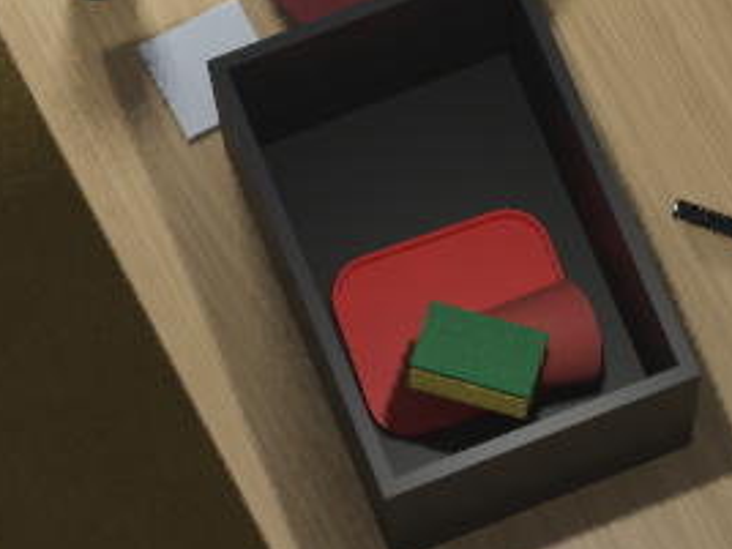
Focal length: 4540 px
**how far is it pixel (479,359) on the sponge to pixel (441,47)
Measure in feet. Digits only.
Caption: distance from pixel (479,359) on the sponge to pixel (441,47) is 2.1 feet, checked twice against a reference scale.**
2.1

